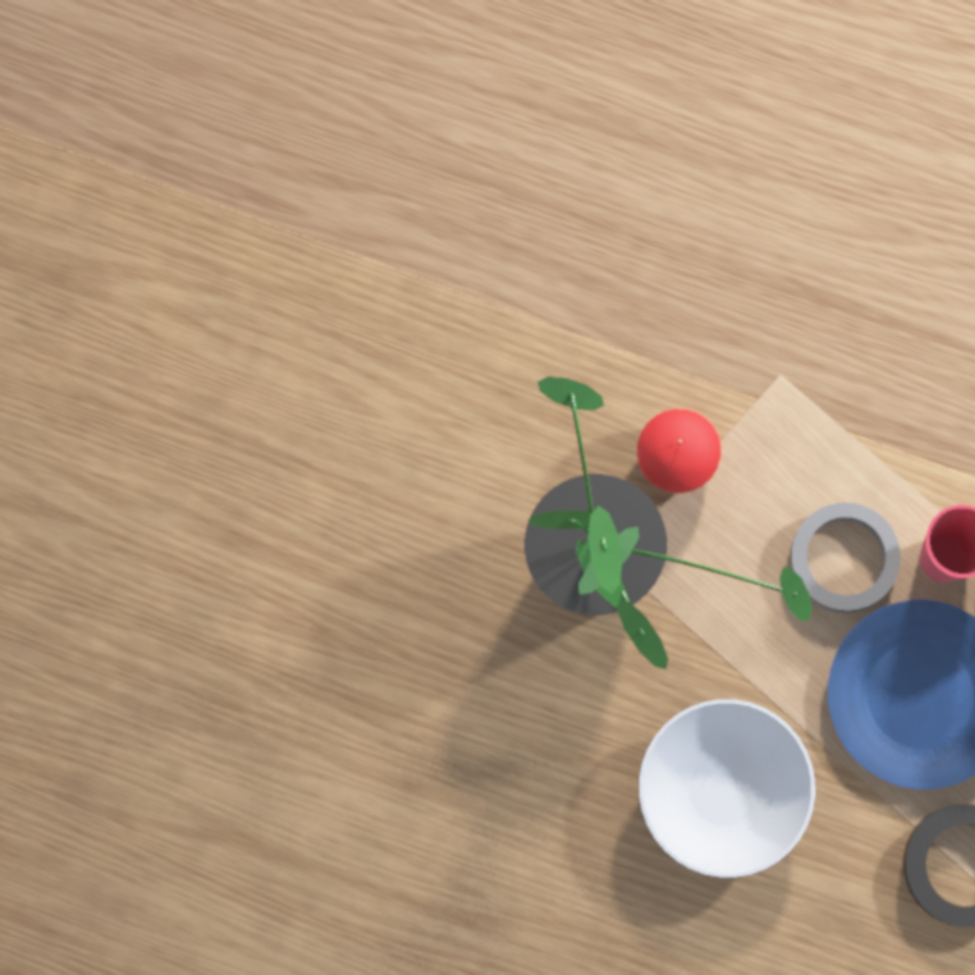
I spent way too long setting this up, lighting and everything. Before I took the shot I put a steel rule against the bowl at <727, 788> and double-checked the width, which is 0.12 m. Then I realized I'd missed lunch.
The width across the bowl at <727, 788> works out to 0.12 m.
